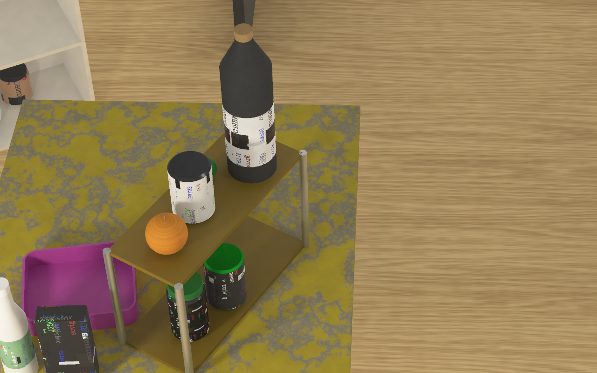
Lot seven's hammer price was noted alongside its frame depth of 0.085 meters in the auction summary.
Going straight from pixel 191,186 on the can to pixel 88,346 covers 0.3 meters.
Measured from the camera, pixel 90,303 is 2.7 meters away.
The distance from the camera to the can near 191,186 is 2.4 meters.
